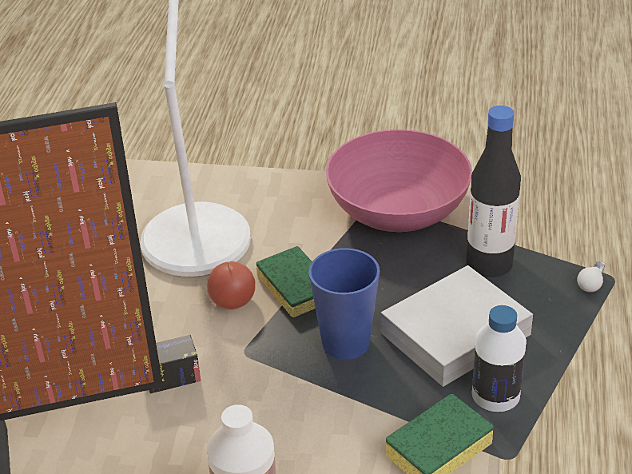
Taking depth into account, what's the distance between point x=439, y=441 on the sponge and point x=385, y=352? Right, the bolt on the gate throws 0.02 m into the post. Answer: 0.17 m
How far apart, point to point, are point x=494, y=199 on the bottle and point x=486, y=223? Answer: 0.04 m
